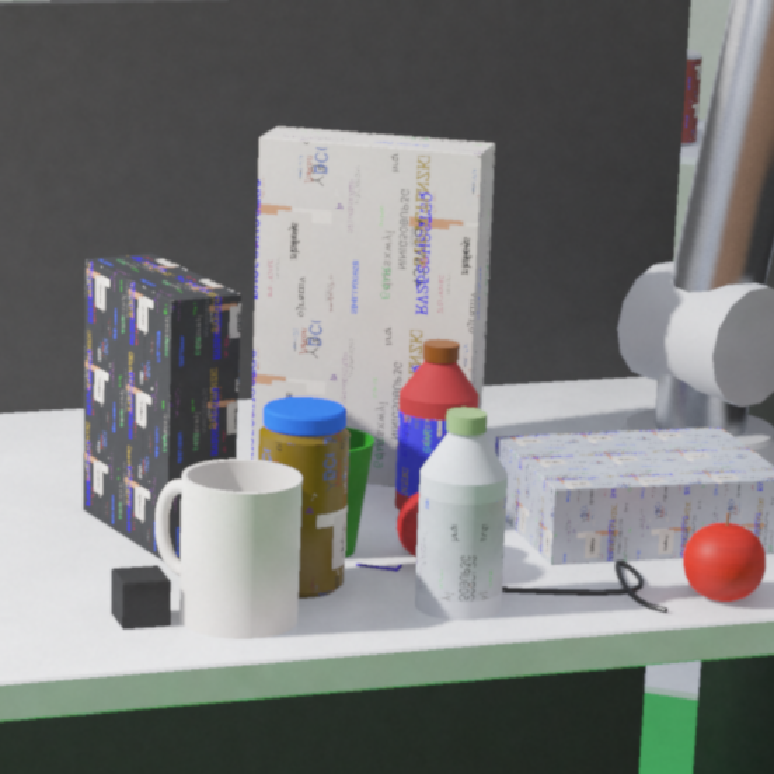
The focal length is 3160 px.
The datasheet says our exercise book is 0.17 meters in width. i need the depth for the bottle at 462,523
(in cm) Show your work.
Physical size ≈ 6.3 cm
Endpoints: (420, 512), (505, 516)
Apparent size = sqrt((505 - 420)^2 + (516 - 512)^2) = 85 px
Depth = focal length * physical size / apparent size = 3160 * 6.3 / 85 = 234.2 cm
